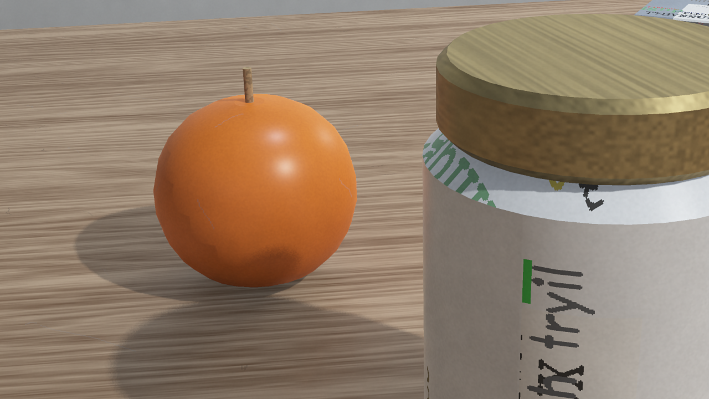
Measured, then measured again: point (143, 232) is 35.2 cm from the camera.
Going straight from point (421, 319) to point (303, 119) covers 6.4 cm.
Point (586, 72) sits 17.9 cm from the camera.
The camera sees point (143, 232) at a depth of 35.2 cm.
